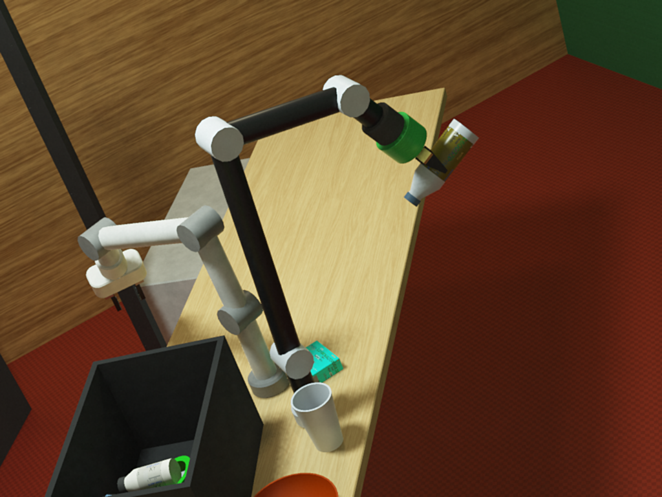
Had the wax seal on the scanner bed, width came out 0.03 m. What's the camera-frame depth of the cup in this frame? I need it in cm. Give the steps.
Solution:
Real size ≈ 6.4 cm
Edge pixels: (301, 422), (336, 413)
Size in the image = √((336 − 301)² + (422 − 413)²) = 36 px
Focal length ≈ 1250 px
Depth = focal length × real size ÷ size in the image = 1250 × 6.4 ÷ 36 = 222.2 cm
